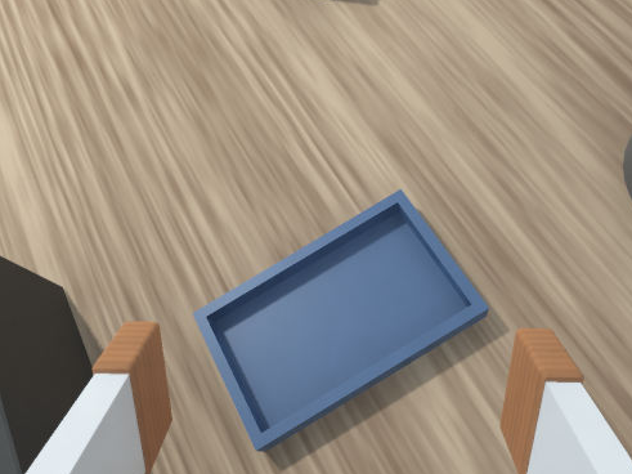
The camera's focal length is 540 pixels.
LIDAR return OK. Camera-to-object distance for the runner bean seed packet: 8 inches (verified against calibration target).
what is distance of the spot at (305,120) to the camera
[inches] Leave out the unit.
10.6

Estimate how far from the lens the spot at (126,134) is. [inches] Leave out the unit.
11.4

